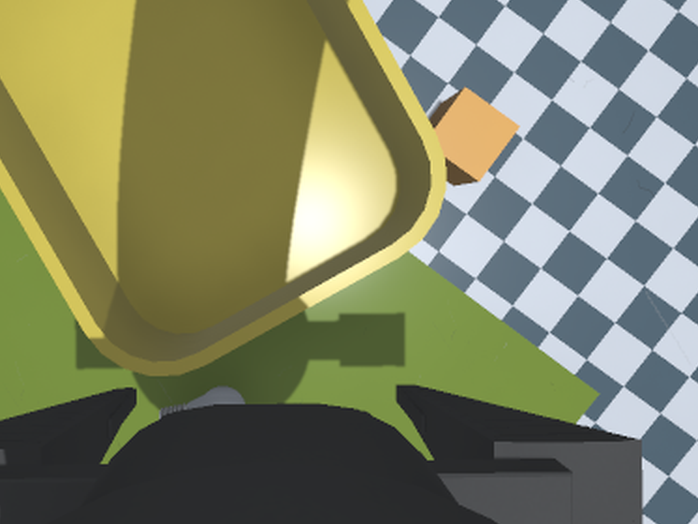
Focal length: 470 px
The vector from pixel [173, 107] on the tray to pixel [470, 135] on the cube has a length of 13.4 centimetres.
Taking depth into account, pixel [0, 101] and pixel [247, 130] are 11.2 centimetres apart.
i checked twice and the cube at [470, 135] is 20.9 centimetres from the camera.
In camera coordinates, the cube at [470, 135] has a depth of 20.9 centimetres.
